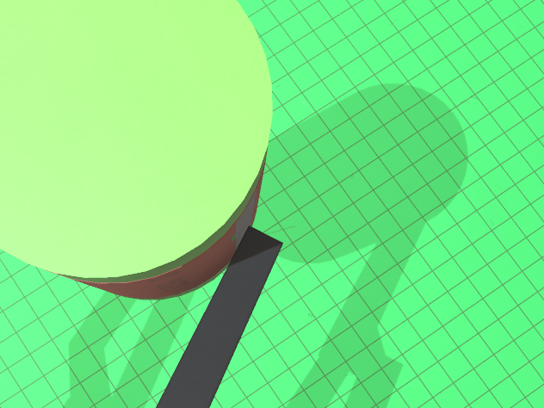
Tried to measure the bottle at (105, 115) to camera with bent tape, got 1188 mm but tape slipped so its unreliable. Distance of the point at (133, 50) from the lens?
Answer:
around 153 mm
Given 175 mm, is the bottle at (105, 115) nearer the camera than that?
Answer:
yep
